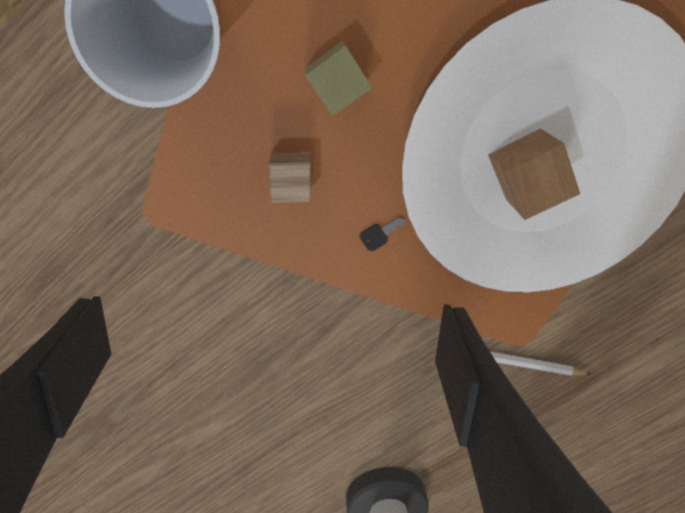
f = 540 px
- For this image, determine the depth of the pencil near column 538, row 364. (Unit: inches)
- 20.2 inches
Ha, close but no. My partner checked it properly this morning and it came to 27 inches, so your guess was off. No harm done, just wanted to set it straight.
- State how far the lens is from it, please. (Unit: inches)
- 27 inches
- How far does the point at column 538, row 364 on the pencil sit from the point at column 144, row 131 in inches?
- 21.2 inches
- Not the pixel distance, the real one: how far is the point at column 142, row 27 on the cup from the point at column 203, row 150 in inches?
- 4.8 inches
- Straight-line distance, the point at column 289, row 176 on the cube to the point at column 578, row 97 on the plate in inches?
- 11.5 inches
